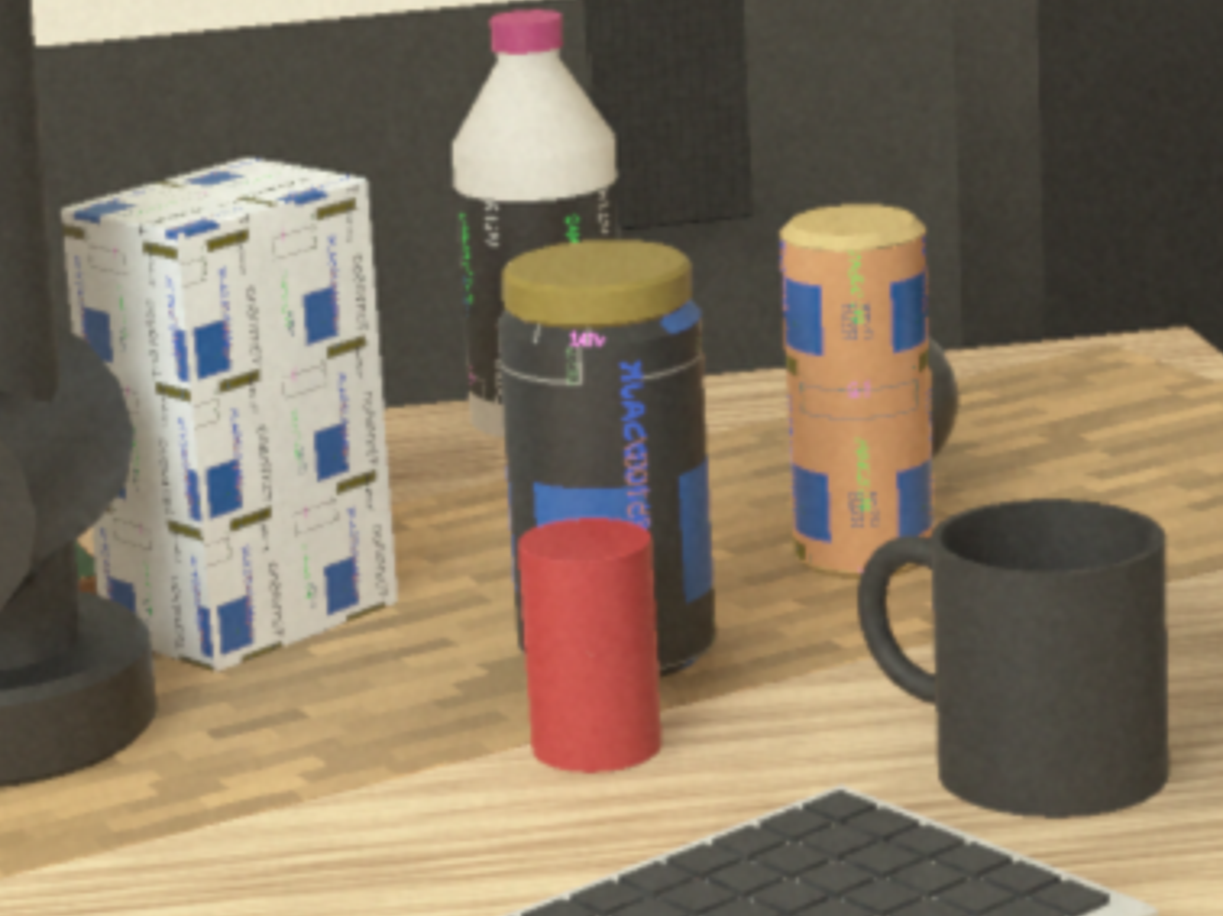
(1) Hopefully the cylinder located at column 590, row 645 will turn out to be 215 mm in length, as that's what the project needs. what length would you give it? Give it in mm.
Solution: Around 84 mm.
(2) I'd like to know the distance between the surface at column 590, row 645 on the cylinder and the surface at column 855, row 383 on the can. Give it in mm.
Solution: Around 203 mm.
